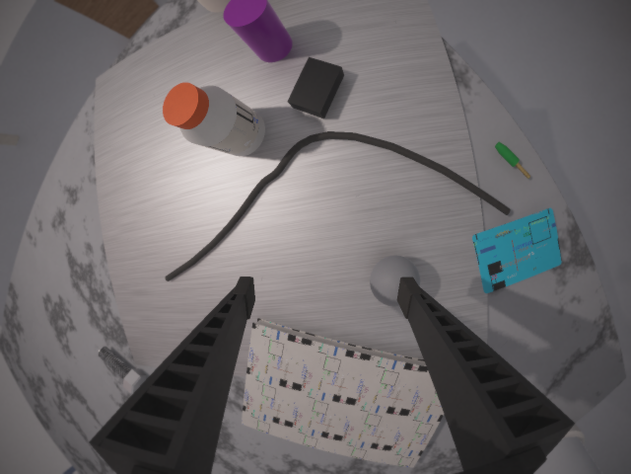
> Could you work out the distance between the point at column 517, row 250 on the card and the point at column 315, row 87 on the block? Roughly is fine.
approximately 9in
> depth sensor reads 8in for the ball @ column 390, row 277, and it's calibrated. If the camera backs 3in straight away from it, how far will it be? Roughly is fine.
11in
